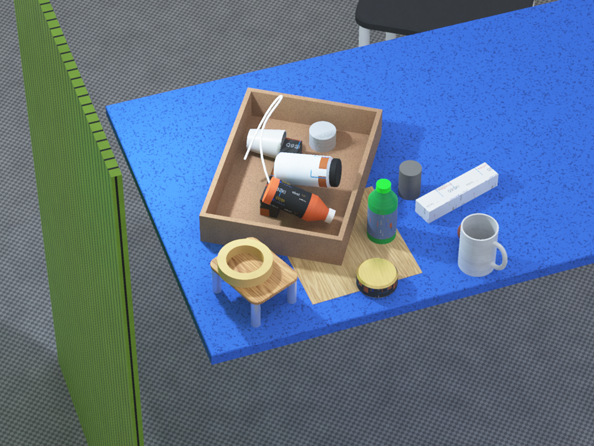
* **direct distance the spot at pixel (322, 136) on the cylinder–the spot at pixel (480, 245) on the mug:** 0.5 metres
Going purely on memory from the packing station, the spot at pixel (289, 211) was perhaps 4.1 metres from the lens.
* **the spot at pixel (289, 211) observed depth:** 4.3 metres
